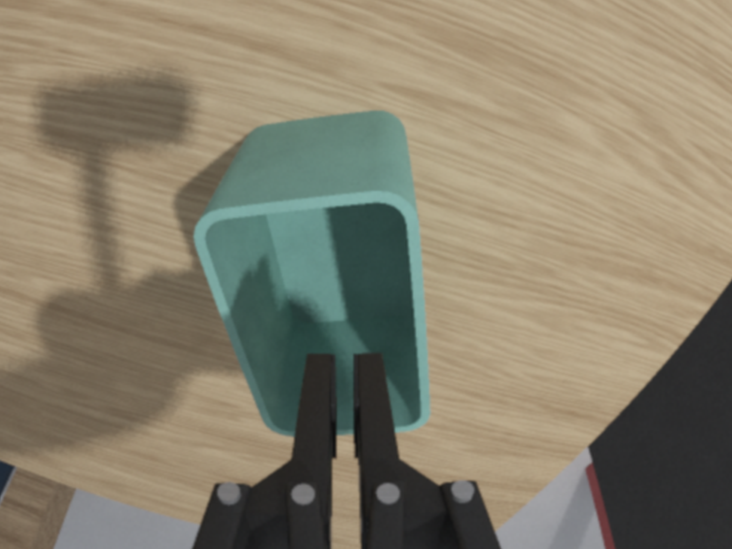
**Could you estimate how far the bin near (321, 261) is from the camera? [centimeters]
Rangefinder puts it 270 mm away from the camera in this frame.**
27cm

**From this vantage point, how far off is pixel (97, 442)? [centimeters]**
38.7cm

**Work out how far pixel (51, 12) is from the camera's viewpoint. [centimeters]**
19.1cm

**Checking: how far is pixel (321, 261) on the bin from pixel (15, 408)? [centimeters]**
31.7cm

